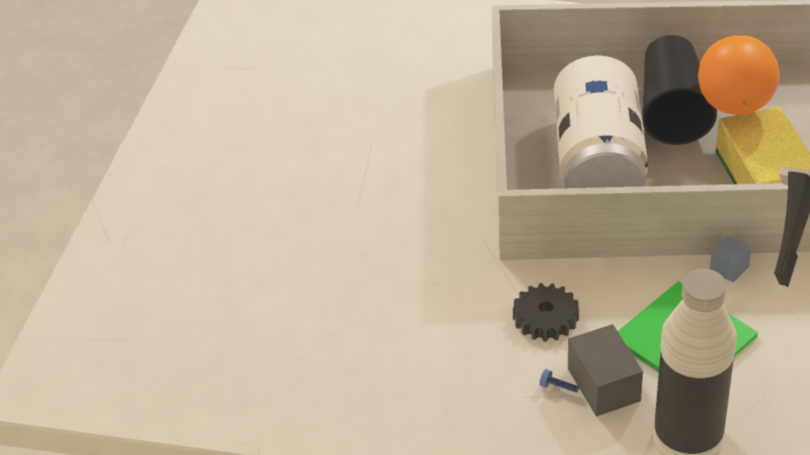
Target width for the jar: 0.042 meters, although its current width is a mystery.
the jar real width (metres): 0.073
